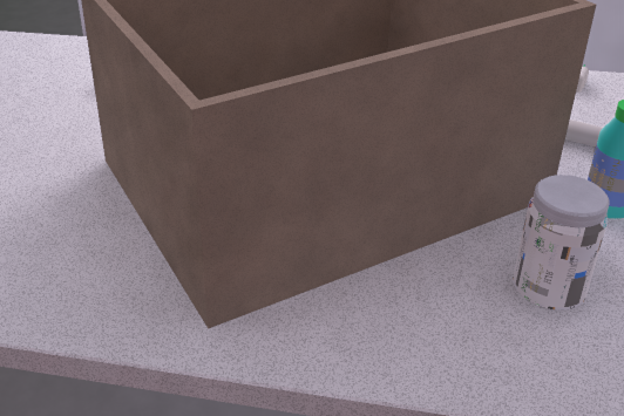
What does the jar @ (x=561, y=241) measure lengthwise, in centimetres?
11.7 cm
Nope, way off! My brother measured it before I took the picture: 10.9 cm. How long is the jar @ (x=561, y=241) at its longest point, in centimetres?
10.9 cm
